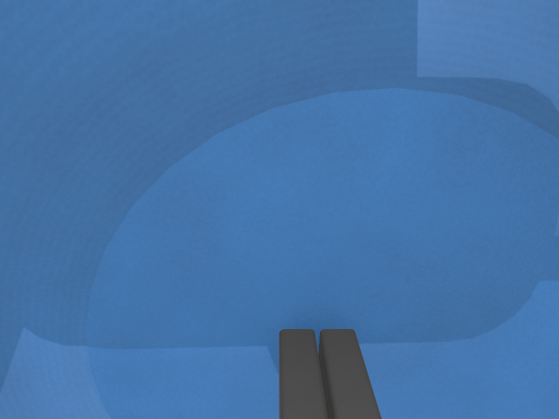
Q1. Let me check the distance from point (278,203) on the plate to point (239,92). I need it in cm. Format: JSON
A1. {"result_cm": 2.4}

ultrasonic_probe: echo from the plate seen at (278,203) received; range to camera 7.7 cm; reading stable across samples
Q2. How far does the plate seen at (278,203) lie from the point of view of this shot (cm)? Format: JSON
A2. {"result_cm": 7.7}

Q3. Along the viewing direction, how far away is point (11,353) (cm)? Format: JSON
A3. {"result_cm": 8.3}

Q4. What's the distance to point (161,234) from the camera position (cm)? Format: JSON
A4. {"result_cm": 7.9}

